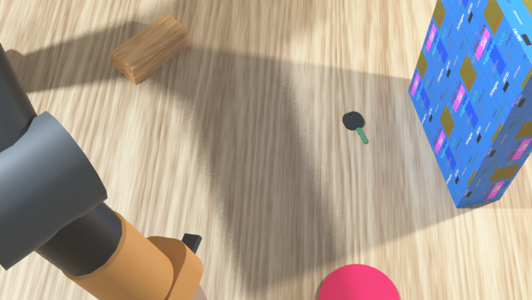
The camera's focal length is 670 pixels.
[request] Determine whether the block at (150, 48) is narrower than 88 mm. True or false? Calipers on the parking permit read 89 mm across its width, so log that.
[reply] True
